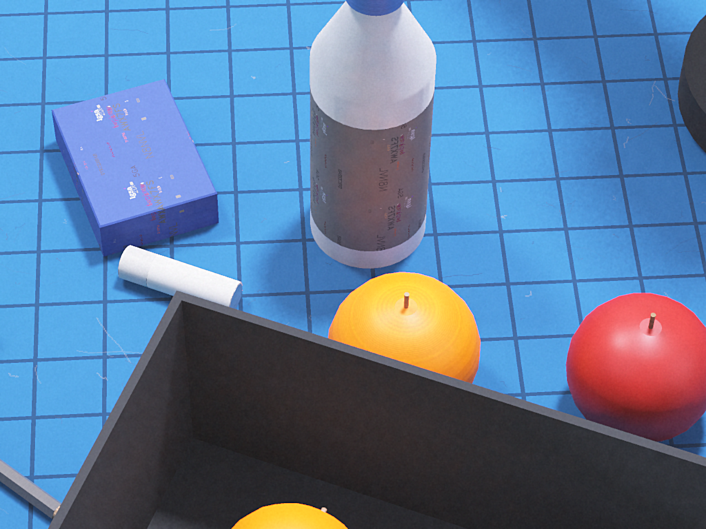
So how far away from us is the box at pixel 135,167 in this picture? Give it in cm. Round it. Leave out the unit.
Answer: 116
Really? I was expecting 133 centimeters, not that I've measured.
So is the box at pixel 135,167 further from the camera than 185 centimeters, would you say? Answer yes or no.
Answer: No.
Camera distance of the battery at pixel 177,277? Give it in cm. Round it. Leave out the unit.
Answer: 113
